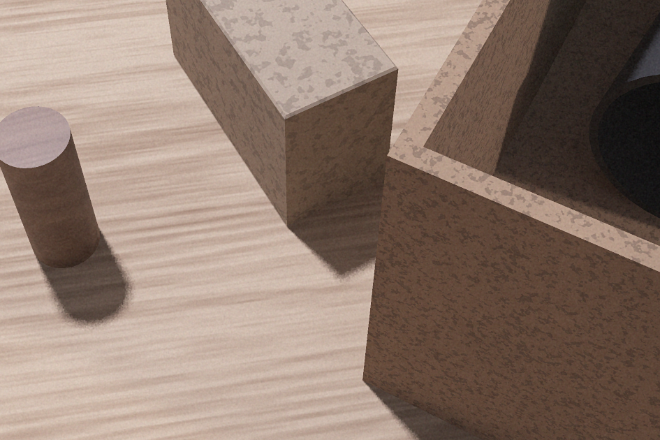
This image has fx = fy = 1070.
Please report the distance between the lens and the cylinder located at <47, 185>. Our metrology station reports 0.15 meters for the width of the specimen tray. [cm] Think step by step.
Real size ≈ 2.2 cm
Edges: (12, 199), (83, 175)
Size in the image = sqrt((83 - 12)^2 + (199 - 175)^2) = 75 px
Distance = focal length * real size / size in the image = 1070 * 2.2 / 75 = 31.4 cm
